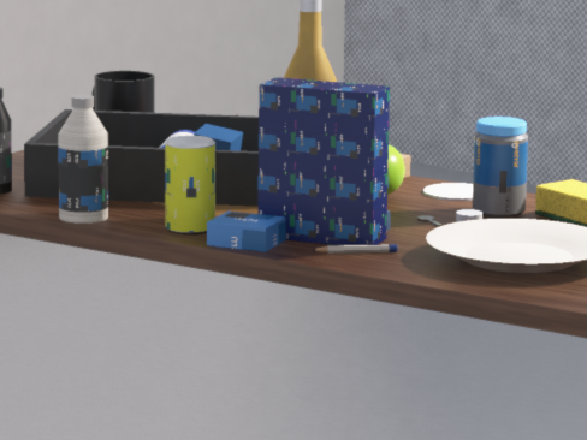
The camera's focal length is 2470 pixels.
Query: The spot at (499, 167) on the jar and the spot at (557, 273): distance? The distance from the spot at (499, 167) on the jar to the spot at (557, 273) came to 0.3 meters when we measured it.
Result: 0.3 meters
